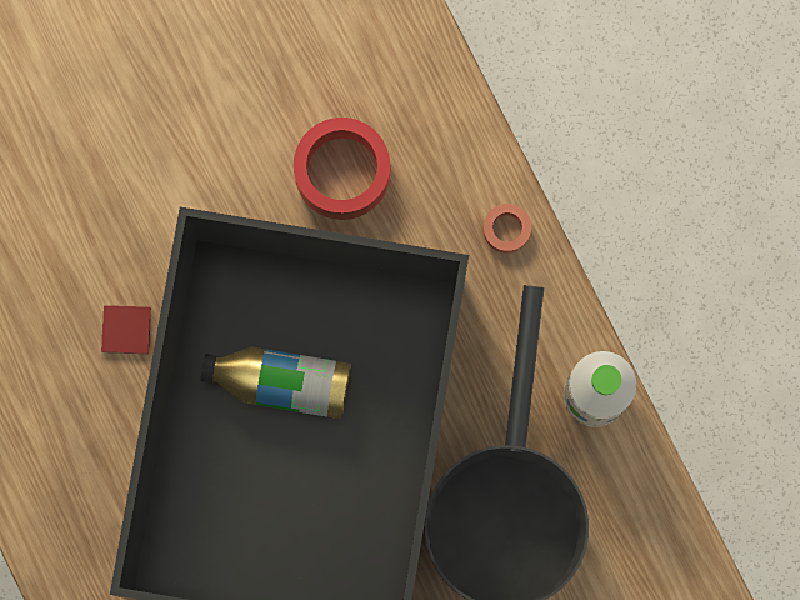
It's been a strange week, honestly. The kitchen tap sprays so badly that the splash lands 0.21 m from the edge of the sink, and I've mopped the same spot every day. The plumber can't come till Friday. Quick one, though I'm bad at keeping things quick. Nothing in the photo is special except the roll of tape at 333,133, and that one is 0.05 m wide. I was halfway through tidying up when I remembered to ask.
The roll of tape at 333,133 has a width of 0.05 m.
